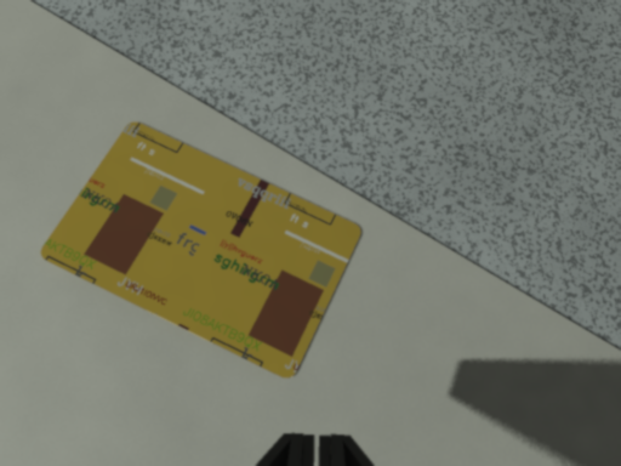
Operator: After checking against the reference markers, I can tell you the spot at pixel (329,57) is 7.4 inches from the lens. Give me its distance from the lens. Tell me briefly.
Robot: 7.4 inches, as you mentioned.
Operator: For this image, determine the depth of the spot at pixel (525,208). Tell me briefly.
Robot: 6.9 inches.
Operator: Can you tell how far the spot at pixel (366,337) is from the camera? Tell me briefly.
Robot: That's 6.1 inches.
